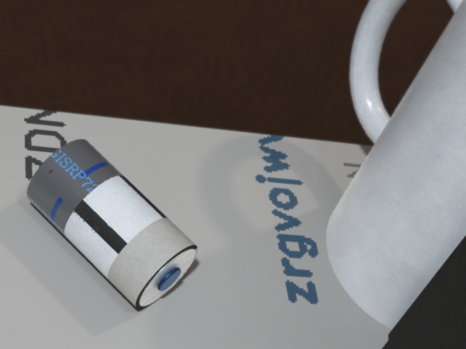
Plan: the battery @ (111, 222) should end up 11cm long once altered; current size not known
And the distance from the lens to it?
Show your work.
Actual span ≈ 5.4 cm
Endpoints: (47, 158), (174, 284)
Apparent span = √((174 − 47)² + (284 − 158)²) = 179 px
Focal length ≈ 1120 px
Depth = focal length × actual span ÷ apparent span = 1120 × 5.4 ÷ 179 = 33.8 cm
